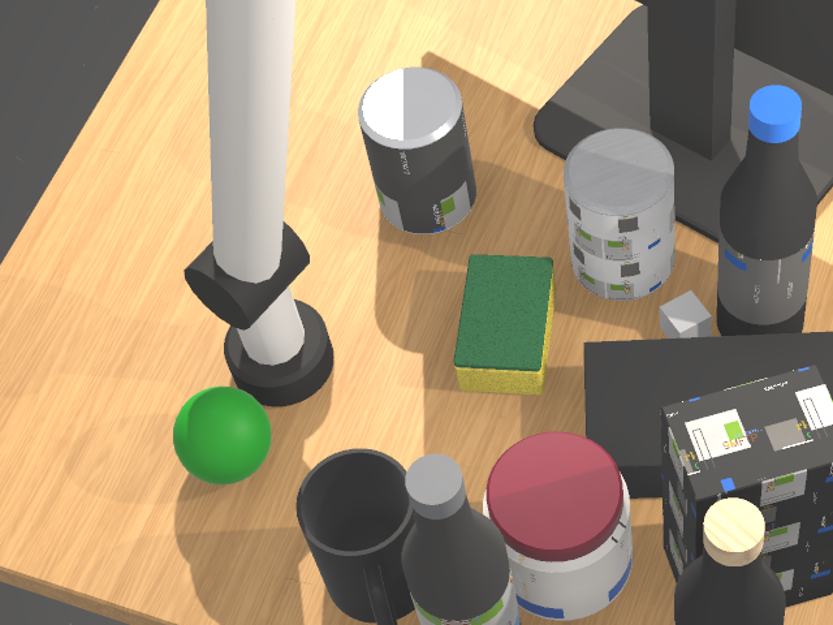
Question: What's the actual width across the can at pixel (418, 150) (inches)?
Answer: 3 in

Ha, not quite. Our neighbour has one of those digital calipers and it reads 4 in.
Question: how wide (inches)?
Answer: 4 in

